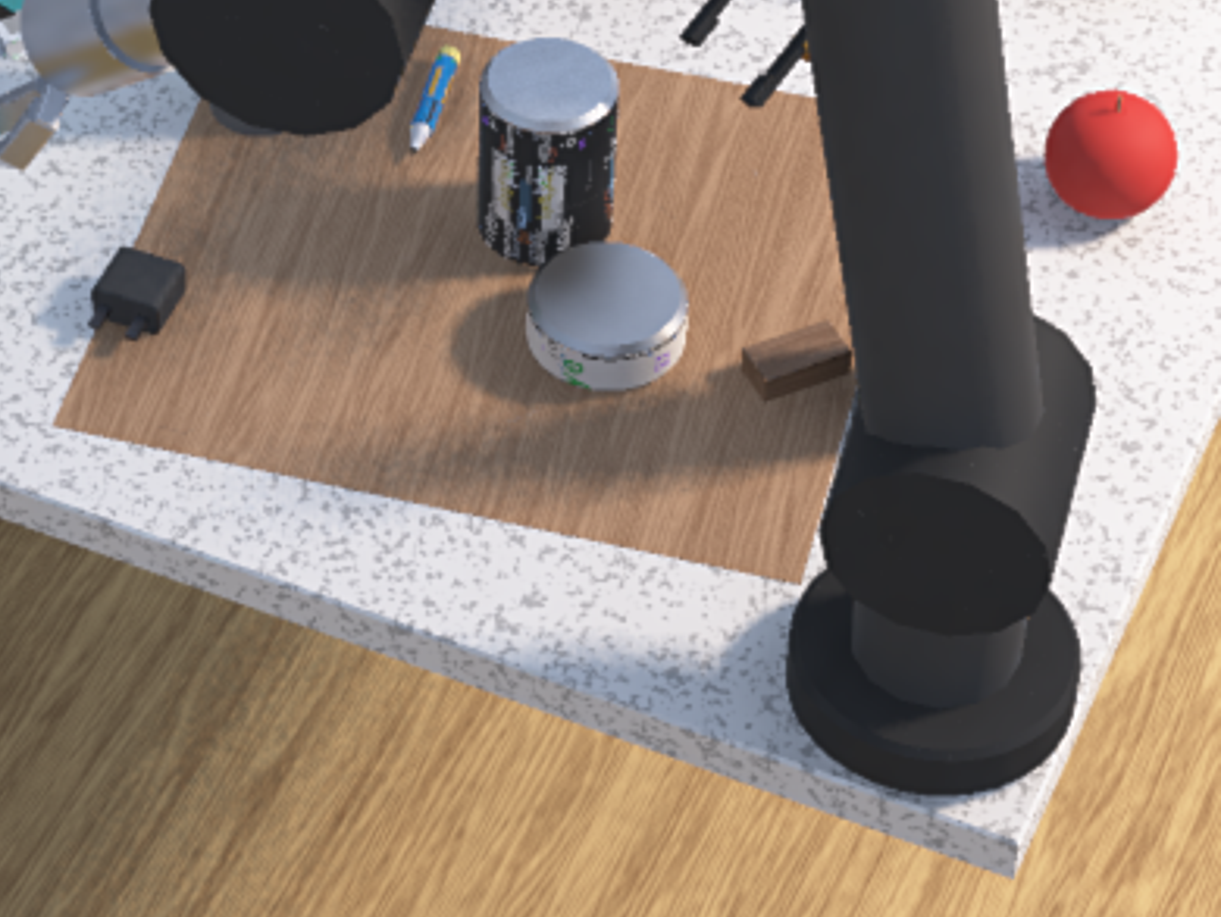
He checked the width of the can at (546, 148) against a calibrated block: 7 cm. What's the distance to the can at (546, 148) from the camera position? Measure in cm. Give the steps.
Actual size = 7.0 cm (given)
Opposite edges: (481, 151), (616, 155)
Apparent size = √((616 - 481)² + (155 - 151)²) = 135 px
Focal length ≈ 4410 px
Distance = focal length × actual size / apparent size = 4410 × 7.0 / 135 = 228.7 cm
